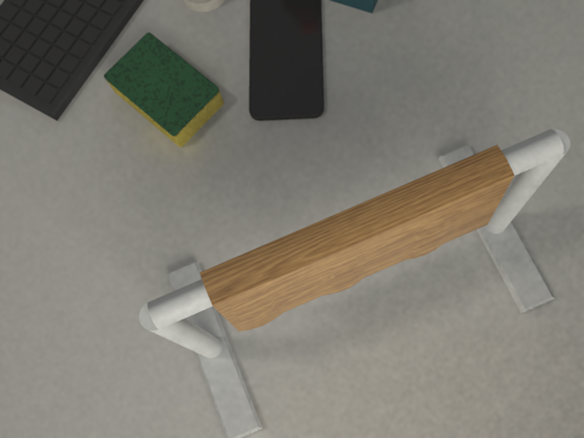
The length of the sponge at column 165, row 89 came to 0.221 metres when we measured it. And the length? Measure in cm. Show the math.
Actual size = 22.1 cm (your figure)
Answer: 22.1 cm
